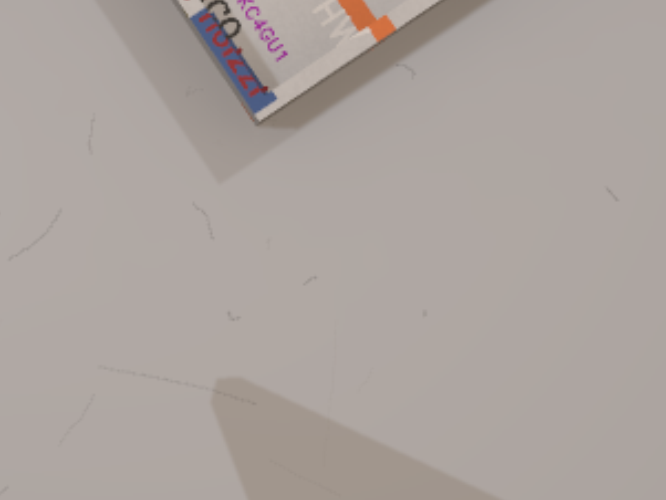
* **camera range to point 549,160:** 17.2 cm
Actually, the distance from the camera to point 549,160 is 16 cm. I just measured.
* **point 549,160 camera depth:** 16 cm
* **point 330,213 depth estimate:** 15.6 cm
